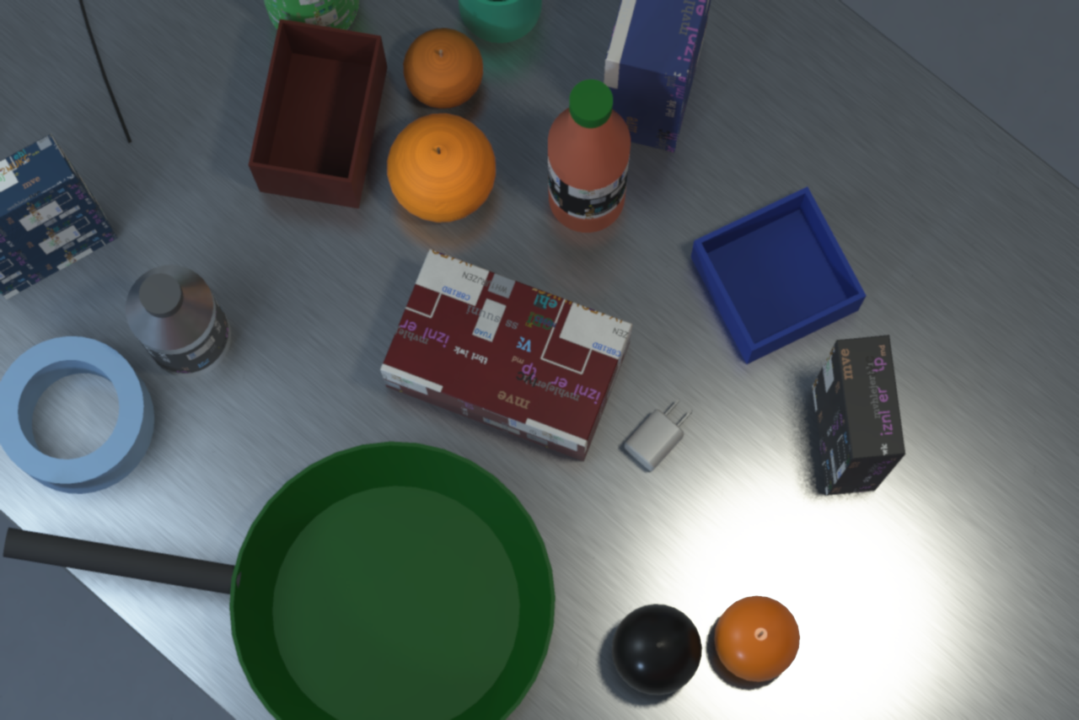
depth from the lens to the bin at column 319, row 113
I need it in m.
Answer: 1.83 meters
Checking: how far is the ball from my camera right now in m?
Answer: 1.68 meters
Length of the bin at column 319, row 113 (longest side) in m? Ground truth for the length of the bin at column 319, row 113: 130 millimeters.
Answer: 0.13 meters
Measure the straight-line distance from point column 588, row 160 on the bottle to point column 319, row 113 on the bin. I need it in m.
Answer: 0.27 meters
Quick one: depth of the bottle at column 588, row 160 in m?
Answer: 1.61 meters
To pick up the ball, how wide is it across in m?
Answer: 0.06 meters
